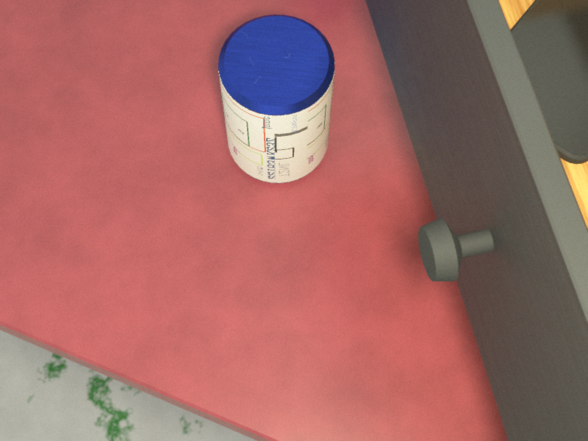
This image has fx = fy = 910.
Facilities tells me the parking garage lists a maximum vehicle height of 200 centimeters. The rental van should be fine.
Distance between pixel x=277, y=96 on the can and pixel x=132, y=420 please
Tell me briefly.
About 101.7 centimeters.
